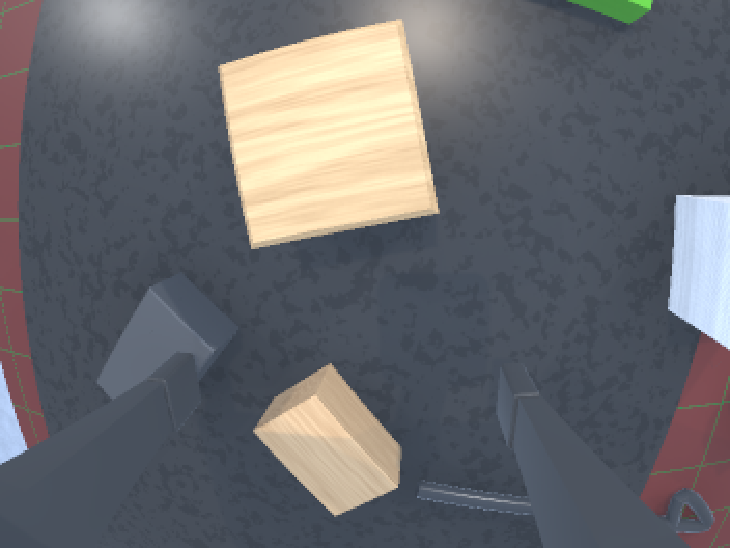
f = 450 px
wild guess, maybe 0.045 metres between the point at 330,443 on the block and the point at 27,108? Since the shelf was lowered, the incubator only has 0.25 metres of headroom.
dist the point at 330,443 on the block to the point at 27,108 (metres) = 0.178
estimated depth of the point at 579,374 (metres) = 0.138
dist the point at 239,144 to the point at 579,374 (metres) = 0.127
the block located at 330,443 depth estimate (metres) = 0.129
